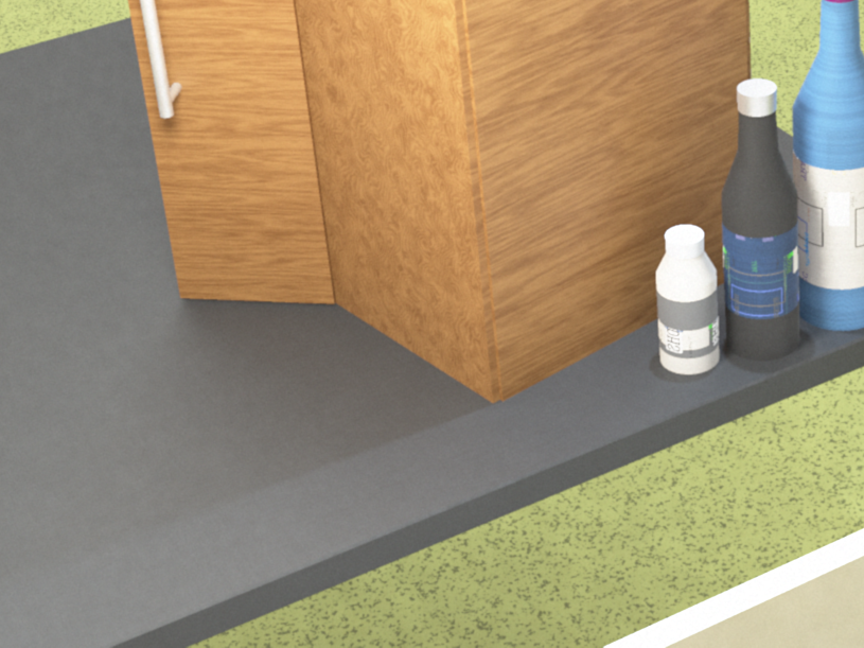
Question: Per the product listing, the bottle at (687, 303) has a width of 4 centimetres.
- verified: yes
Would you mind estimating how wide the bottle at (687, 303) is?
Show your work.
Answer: Physical span ≈ 4.0 cm (given)
So the width is 4.0 cm.
